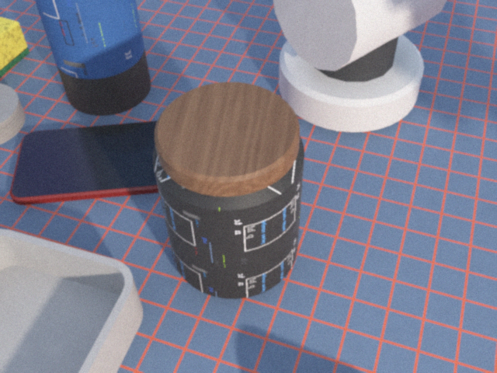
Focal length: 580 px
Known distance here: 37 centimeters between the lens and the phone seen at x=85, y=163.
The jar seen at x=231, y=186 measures 6.7 centimeters across.
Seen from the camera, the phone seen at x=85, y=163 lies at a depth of 37 centimeters.
